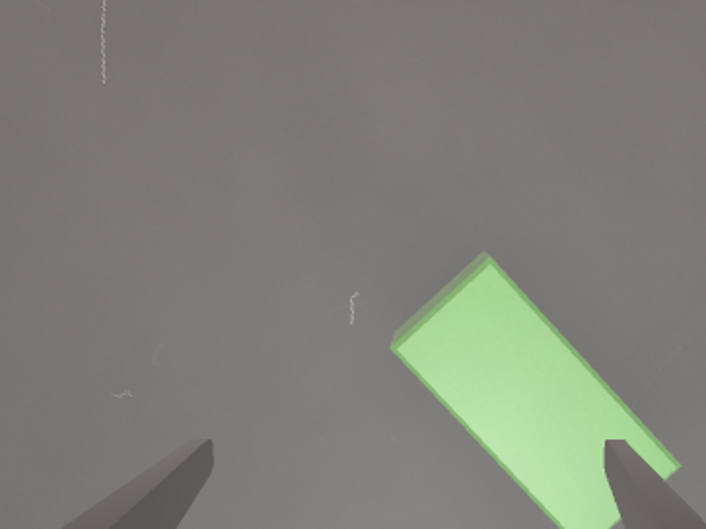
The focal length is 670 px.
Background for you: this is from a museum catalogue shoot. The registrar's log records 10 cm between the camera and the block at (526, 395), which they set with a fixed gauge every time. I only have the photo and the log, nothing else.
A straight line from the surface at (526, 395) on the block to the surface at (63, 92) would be 9 cm long.
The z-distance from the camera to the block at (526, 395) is 10 cm.
